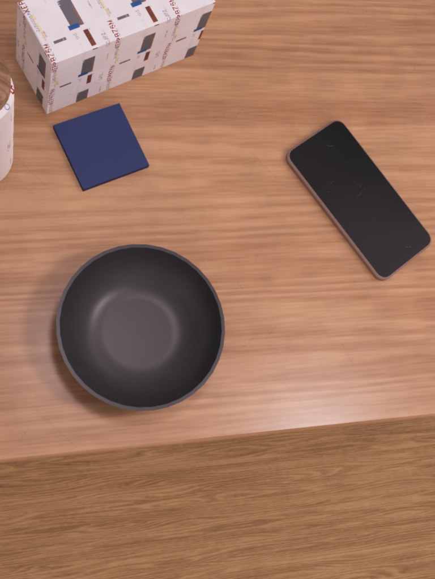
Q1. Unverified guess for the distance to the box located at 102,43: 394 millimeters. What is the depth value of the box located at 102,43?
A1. roughly 678 millimeters

